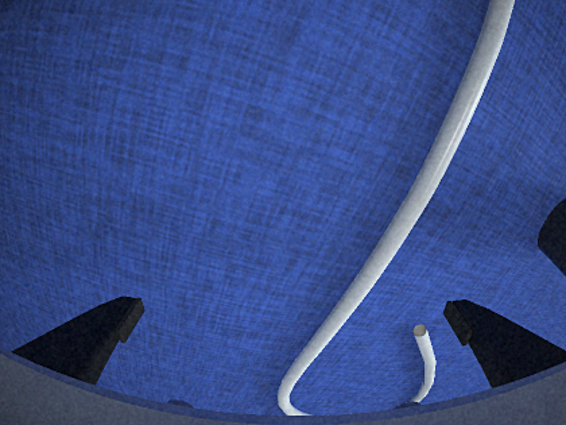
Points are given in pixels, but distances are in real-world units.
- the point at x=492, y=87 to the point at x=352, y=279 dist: 8 centimetres.
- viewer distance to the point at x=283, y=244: 9 centimetres.
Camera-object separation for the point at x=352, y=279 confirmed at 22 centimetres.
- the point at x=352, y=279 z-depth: 22 centimetres.
